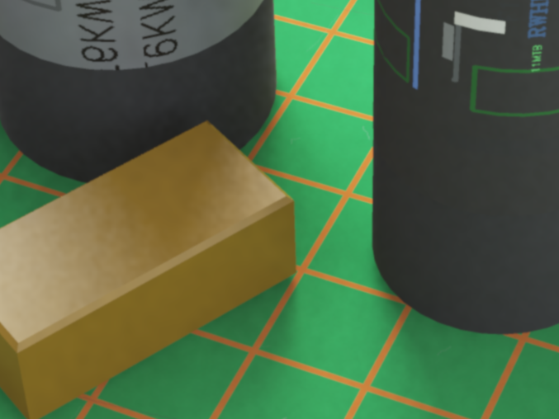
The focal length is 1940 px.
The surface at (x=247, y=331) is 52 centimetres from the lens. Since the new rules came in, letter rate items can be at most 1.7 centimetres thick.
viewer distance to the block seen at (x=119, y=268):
49.5 centimetres.
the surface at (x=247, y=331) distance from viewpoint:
52 centimetres.
